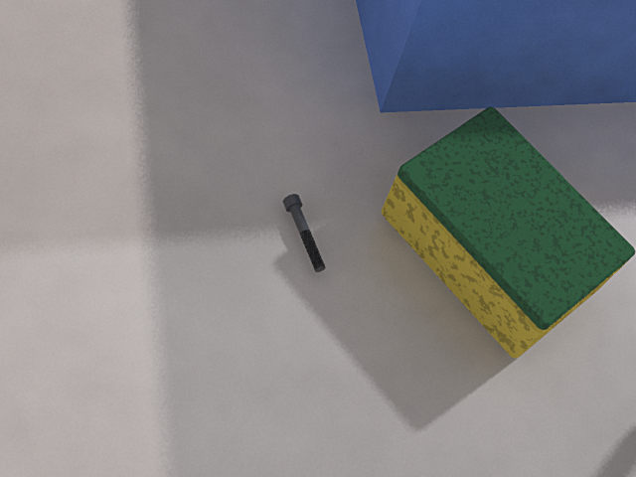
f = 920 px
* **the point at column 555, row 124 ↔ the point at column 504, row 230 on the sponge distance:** 0.1 metres
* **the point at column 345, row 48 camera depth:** 0.46 metres
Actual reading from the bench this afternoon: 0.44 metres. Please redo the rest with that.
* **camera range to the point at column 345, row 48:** 0.44 metres
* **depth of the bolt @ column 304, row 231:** 0.38 metres
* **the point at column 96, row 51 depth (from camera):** 0.42 metres
